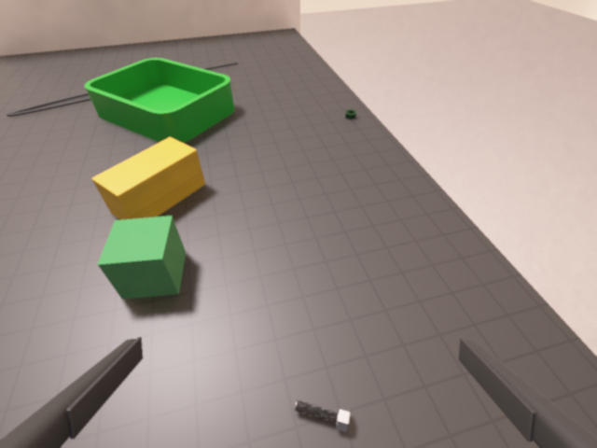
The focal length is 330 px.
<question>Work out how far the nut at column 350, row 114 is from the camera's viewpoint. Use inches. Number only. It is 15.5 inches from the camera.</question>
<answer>15.5</answer>
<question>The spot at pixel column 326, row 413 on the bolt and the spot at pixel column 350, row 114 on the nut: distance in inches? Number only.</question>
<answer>12.6</answer>
